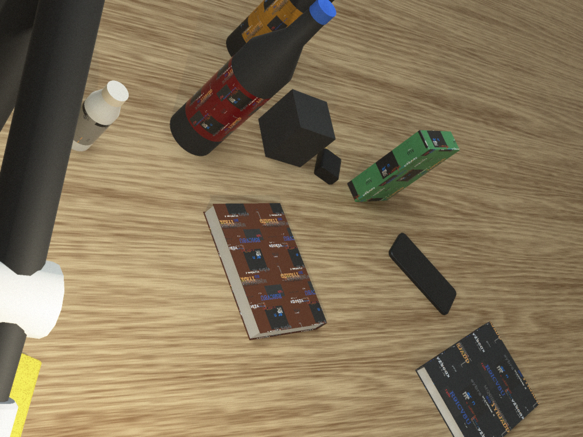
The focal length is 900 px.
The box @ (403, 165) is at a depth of 1.416 m.
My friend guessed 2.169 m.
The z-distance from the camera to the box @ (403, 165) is 1.416 m.
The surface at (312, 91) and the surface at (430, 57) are 0.463 m apart.
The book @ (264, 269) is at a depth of 1.229 m.
